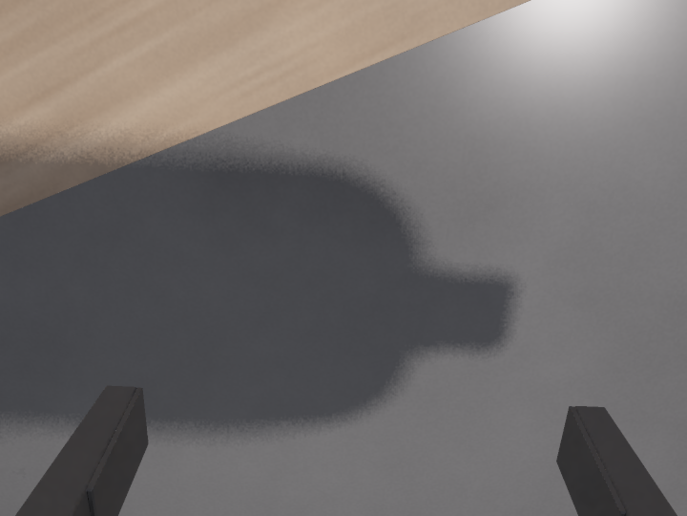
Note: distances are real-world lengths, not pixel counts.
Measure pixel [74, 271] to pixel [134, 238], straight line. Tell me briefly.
Between pixel [74, 271] and pixel [134, 238], the distance is 1.6cm.
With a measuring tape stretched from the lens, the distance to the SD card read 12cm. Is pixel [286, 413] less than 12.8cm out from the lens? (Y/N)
N
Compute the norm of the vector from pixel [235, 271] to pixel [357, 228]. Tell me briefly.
As the crow flies, pixel [235, 271] to pixel [357, 228] is 2.7cm.
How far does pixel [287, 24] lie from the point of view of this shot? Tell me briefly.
The camera is separated from pixel [287, 24] by 11.2cm.
